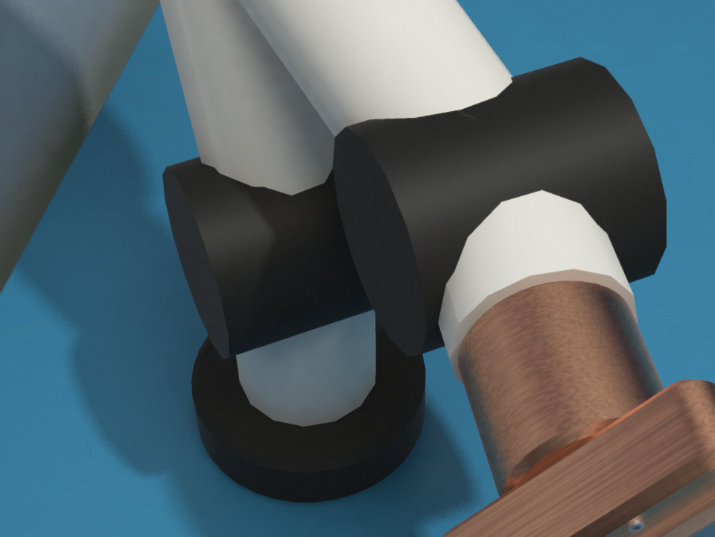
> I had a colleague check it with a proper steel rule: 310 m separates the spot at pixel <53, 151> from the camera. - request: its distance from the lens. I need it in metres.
That 310 m doesn't fit this picture. I'd estimate 0.984 m.
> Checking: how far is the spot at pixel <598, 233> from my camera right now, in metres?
0.564 m
